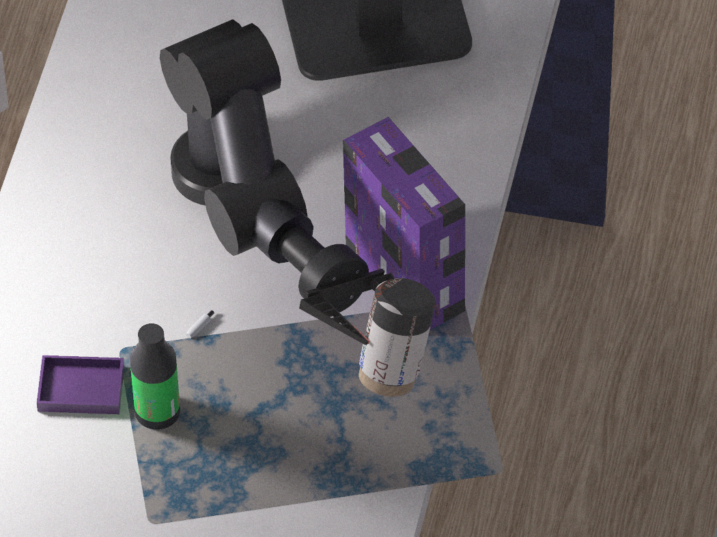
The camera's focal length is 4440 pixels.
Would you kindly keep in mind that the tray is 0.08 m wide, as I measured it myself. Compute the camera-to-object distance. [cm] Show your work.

Real span ~ 8.0 cm (your figure)
Opposite edges: (39, 383), (121, 386)
Apparent span = sqrt((121 - 39)**2 + (386 - 383)**2) = 82 px
Distance from the camera = focal length * real span / apparent span = 4440 * 8.0 / 82 = 433.2 cm
